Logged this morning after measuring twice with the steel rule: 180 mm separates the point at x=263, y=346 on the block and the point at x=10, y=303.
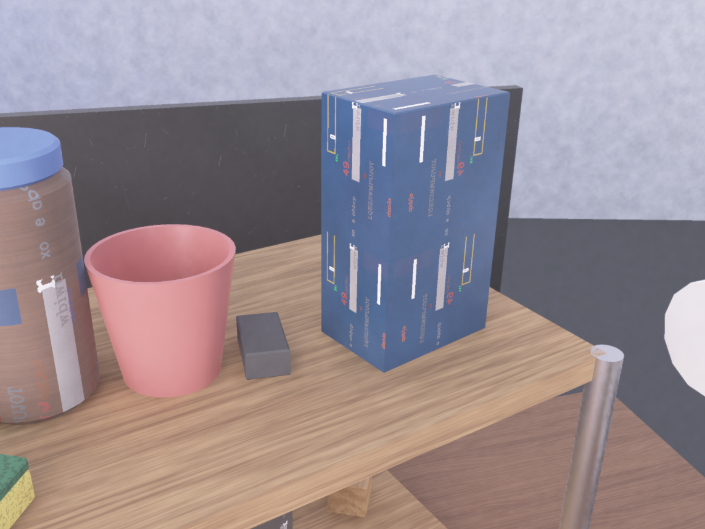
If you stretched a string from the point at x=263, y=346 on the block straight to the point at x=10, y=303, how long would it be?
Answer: 180 mm
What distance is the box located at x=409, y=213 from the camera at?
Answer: 537 mm
